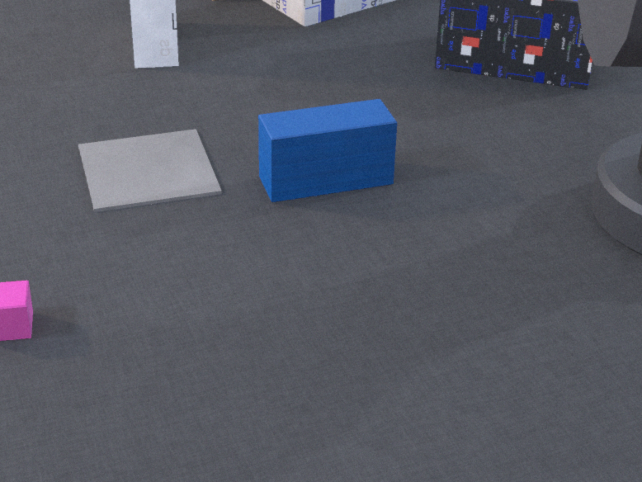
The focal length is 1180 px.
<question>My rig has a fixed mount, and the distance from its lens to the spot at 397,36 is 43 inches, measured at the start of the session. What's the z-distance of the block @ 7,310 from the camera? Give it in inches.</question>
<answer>around 28.2 inches</answer>
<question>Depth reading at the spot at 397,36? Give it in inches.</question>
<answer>43 inches</answer>
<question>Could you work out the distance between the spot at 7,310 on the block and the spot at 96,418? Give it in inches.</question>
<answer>around 3.7 inches</answer>
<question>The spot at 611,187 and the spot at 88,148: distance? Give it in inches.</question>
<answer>around 15.5 inches</answer>
